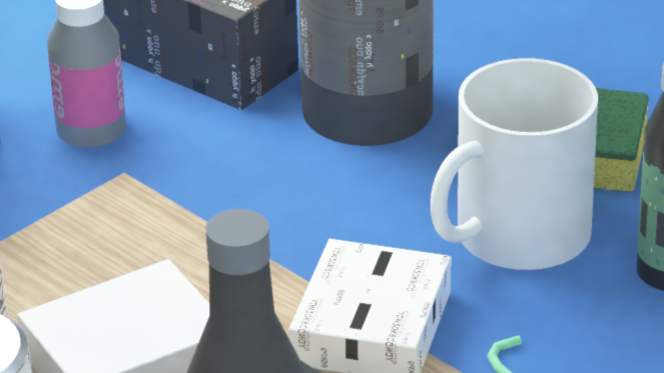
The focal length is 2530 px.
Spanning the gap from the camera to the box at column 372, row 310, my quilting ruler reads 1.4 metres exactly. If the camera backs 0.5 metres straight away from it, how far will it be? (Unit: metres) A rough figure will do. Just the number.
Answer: 1.9
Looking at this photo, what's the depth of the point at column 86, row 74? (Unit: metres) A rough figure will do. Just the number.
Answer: 1.6
